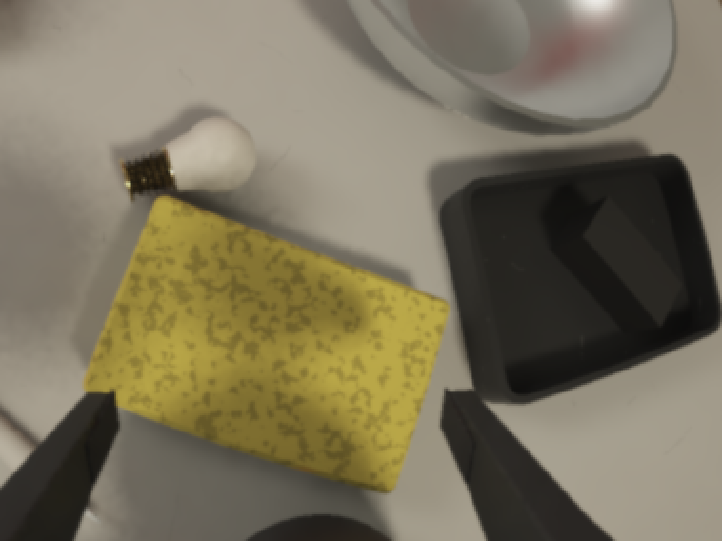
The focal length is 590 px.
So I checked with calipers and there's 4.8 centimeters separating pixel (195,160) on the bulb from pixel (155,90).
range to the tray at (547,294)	24.3 centimeters.
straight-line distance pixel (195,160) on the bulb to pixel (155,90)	4.8 centimeters.
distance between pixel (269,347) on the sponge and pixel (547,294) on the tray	12.3 centimeters.
